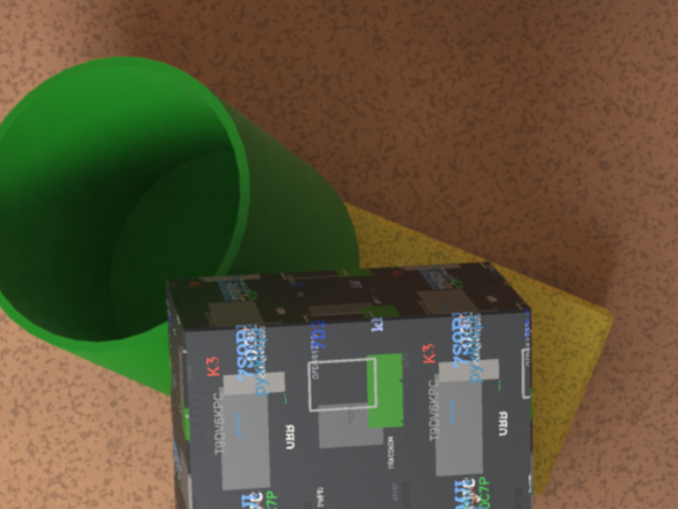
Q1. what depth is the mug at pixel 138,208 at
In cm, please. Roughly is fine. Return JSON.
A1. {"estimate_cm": 88}

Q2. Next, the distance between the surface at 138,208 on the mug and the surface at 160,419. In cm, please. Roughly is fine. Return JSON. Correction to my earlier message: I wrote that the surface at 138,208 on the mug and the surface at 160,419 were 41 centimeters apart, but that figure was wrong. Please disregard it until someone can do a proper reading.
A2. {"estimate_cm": 7}

